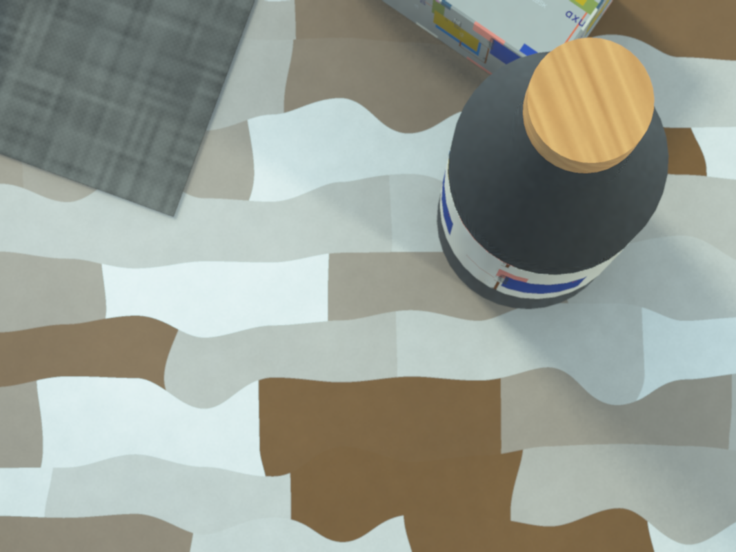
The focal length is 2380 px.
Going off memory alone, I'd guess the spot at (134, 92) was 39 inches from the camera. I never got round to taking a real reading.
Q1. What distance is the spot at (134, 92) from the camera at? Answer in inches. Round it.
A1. 31 inches.

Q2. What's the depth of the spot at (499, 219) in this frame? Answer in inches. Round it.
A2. 25 inches.

